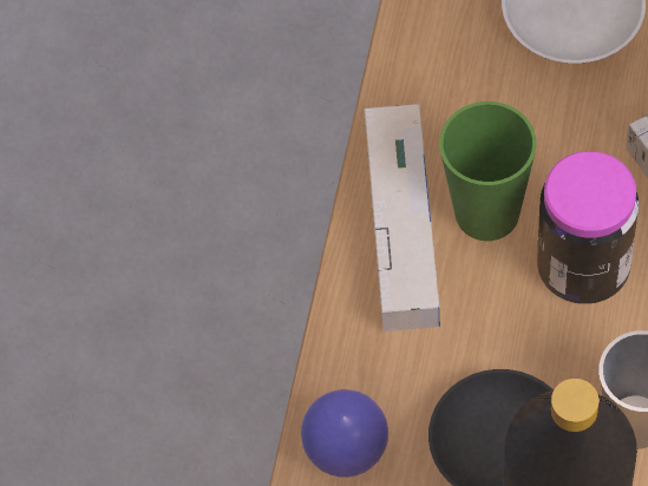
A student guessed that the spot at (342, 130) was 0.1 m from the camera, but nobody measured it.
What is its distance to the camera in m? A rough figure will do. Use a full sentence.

The distance between the lens and the spot at (342, 130) is 2.9 m.

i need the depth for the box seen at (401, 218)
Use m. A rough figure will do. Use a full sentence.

The camera sees the box seen at (401, 218) at a depth of 1.8 m.

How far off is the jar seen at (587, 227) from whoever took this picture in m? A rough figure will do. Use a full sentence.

The jar seen at (587, 227) sits 1.7 m from the camera.

